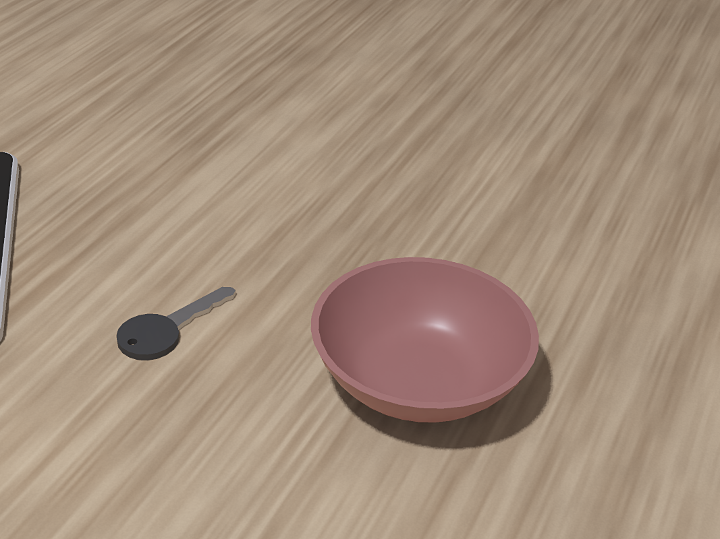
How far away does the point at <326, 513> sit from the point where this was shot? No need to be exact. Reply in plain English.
Relative to the camera, the point at <326, 513> sits at a depth of 37 centimeters.
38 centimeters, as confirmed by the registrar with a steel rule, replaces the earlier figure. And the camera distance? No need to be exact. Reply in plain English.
Seen from the camera, the point at <326, 513> lies at a depth of 38 centimeters.
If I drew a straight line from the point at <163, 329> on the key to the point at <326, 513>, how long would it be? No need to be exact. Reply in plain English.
In the real scene, the point at <163, 329> on the key and the point at <326, 513> are separated by 12 centimeters, point to point.
